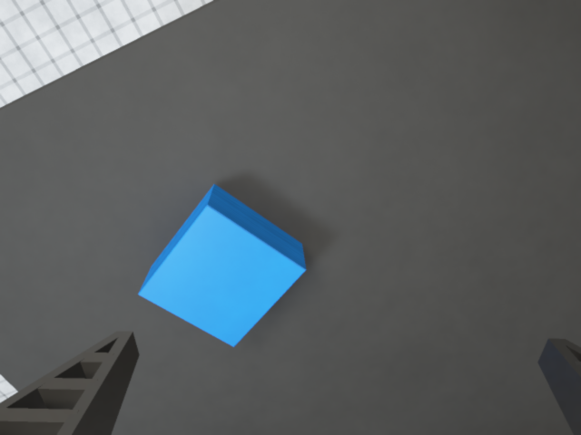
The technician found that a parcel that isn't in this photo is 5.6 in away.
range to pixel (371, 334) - 16.7 in.
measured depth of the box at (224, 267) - 12.9 in.
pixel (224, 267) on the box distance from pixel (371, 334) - 7.3 in.
